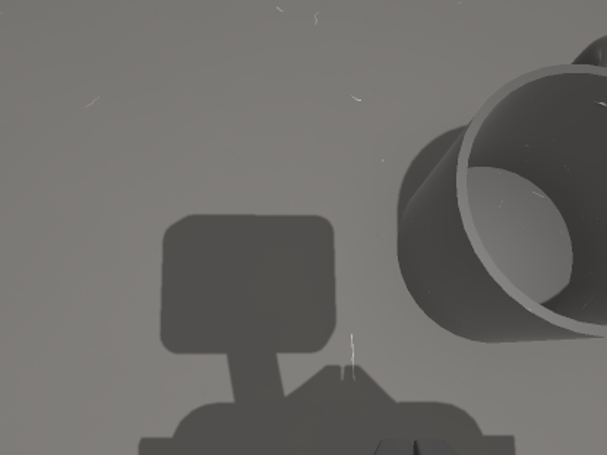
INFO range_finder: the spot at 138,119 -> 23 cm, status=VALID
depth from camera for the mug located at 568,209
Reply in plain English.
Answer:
The depth is 21.5 cm.
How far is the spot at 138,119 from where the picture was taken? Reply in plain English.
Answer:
23 cm from the camera.
